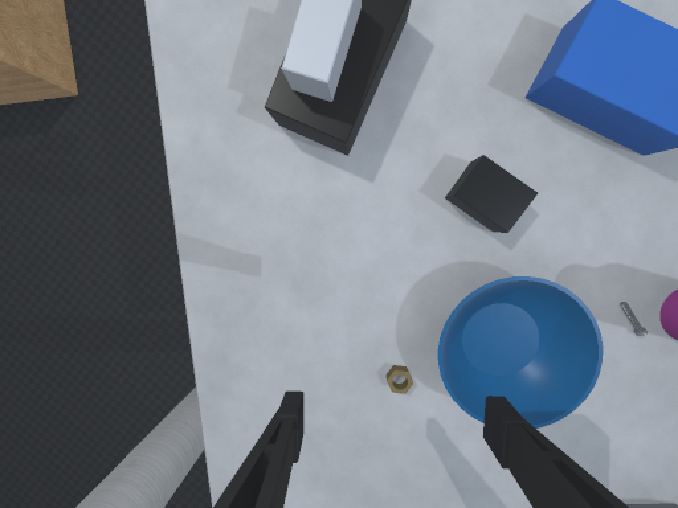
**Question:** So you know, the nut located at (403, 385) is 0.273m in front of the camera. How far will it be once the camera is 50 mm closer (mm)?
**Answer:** It works out to 223 mm.

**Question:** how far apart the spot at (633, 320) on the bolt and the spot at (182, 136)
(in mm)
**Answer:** It comes to 395 mm.

